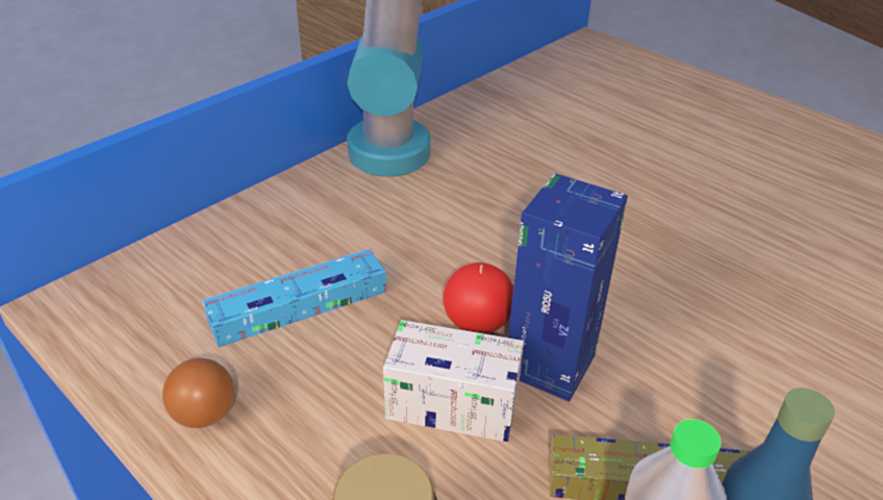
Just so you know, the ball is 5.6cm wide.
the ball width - 5.6cm
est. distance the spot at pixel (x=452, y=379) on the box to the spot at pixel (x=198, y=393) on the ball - 20.6cm
